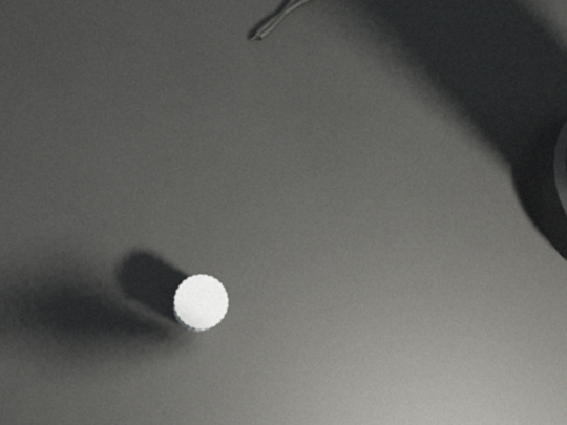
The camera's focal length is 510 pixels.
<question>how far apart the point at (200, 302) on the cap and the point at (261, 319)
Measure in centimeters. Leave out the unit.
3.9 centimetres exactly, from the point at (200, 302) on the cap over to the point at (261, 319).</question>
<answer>3.9</answer>
